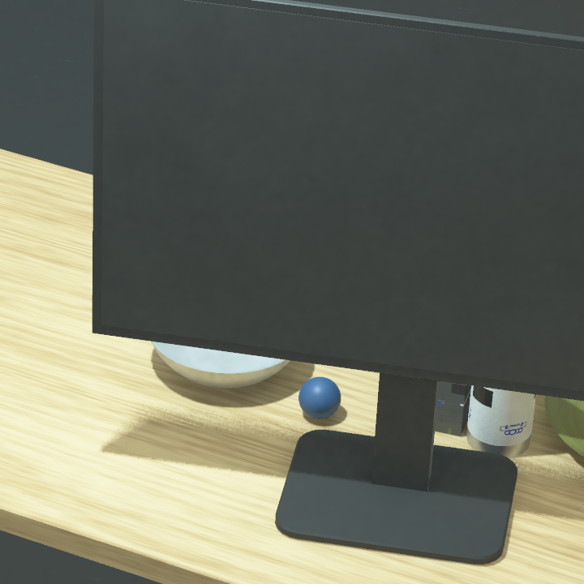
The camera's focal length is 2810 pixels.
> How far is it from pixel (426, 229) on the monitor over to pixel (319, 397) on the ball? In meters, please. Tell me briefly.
Looks like 0.32 meters.
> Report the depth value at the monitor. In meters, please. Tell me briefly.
About 2.55 meters from the camera.
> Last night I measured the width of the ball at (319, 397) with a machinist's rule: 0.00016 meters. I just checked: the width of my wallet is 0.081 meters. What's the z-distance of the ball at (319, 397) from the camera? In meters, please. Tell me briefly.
2.8 meters from the camera.
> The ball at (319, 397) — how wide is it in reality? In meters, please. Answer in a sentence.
That 0.00016 meters doesn't fit this picture. I'd estimate 0.04 meters.
